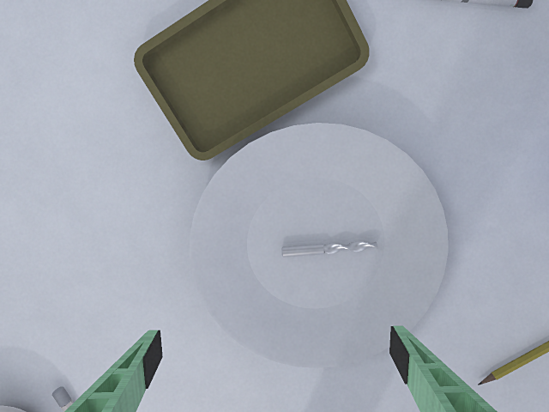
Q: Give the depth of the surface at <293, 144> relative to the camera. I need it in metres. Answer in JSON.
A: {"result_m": 0.279}
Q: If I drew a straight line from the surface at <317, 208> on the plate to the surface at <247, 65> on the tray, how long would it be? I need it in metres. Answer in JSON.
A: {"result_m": 0.119}
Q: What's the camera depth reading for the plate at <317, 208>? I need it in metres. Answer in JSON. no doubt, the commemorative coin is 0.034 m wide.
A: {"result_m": 0.304}
